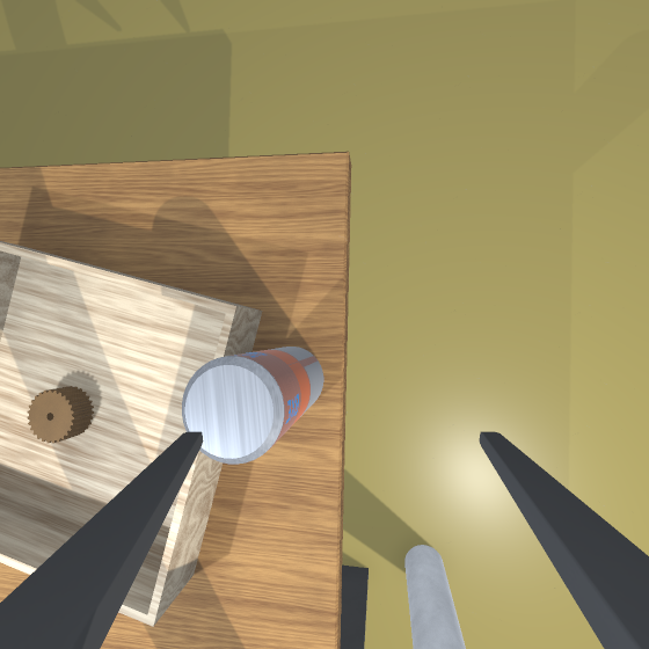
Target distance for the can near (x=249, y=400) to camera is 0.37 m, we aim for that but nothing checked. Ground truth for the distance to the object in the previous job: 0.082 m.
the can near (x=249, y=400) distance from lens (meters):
0.182
